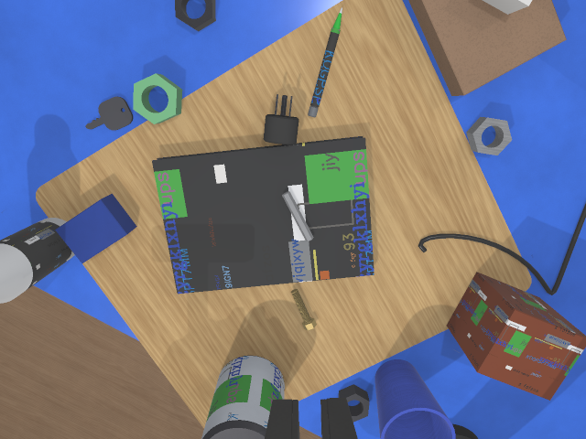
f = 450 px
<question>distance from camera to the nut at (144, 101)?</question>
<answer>Approximately 16 inches.</answer>
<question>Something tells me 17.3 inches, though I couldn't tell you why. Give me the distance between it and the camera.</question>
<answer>Depth: 16 inches.</answer>
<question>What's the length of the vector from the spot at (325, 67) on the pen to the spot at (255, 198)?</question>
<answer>I get 5.4 inches.</answer>
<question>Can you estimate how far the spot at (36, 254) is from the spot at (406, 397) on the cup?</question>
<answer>roughly 14 inches</answer>
